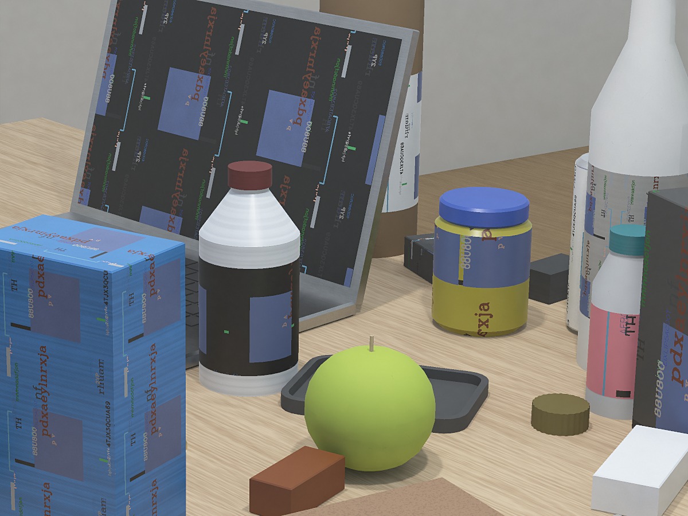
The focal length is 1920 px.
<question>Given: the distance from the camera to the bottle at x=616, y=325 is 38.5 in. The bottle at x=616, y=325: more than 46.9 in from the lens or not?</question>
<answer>No</answer>
